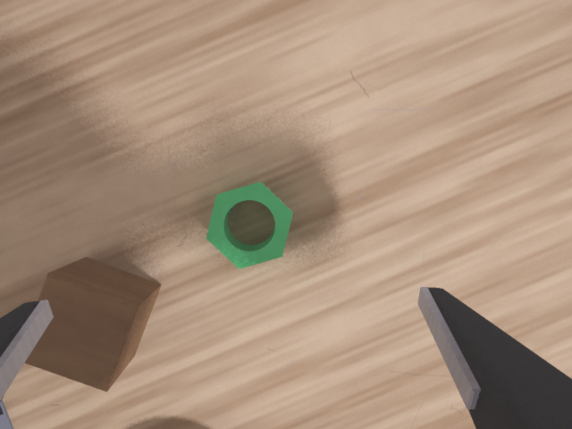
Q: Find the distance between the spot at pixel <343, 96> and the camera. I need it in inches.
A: 6.1 inches
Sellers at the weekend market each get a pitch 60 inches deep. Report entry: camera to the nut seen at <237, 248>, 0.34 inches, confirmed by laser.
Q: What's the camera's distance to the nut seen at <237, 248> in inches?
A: Roughly 5.7 inches. The 0.34 inches figure must have the wrong number or unit.
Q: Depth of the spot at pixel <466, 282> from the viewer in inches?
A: 6.4 inches
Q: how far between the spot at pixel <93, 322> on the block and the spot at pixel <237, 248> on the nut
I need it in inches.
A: 1.9 inches
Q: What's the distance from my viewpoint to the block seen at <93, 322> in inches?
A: 5.1 inches
